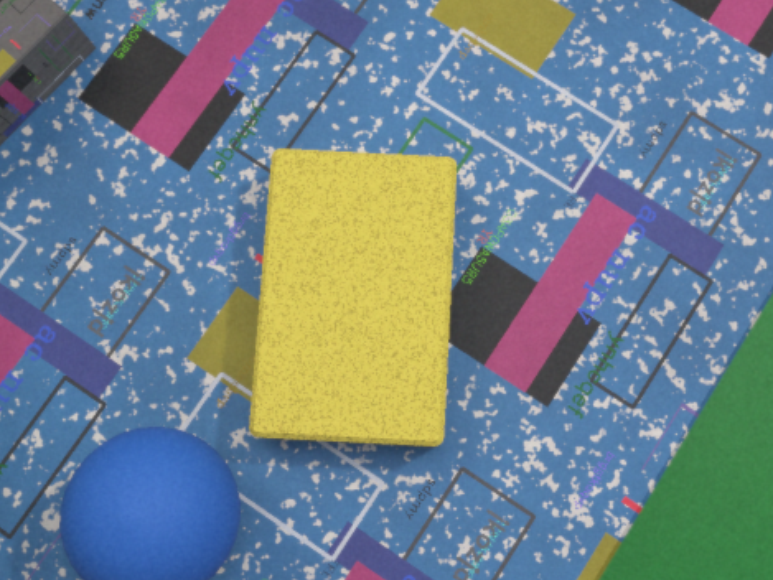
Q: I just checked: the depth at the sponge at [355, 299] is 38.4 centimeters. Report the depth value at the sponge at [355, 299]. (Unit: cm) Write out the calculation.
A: Depth = 38.4 cm (your figure)
Answer: 38.4 cm
